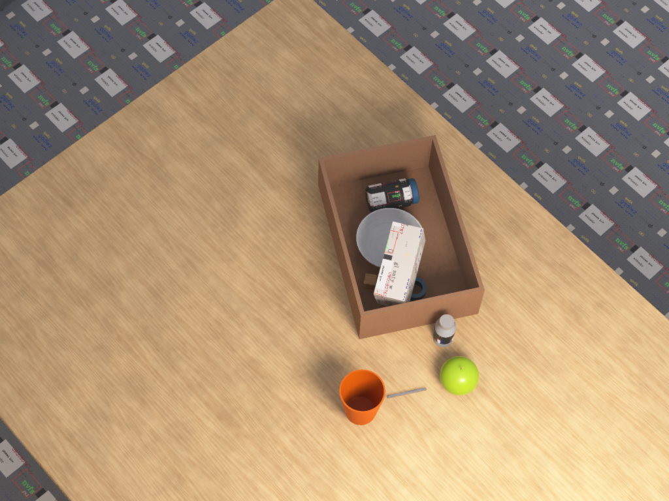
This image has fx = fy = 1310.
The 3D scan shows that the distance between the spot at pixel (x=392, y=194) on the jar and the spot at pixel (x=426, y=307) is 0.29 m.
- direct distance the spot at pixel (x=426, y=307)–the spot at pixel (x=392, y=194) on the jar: 0.29 m
